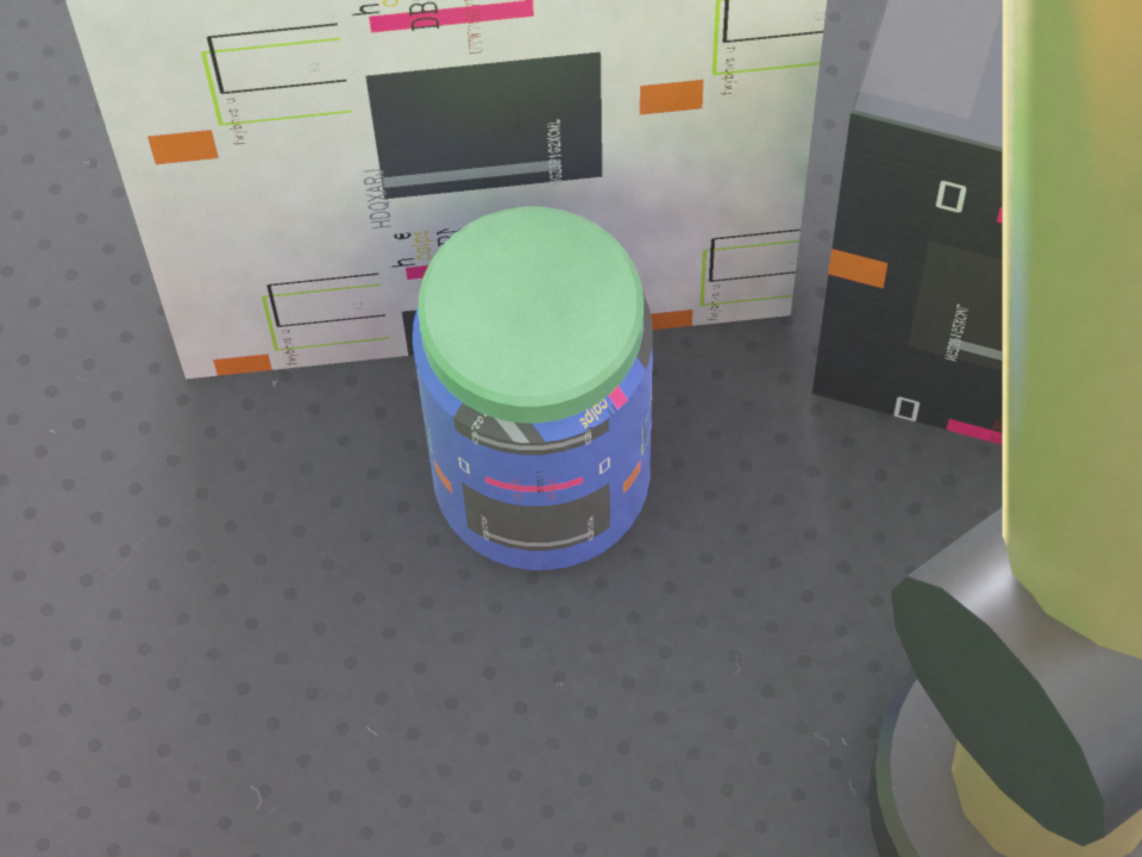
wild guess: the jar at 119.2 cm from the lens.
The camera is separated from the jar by 78.6 cm.
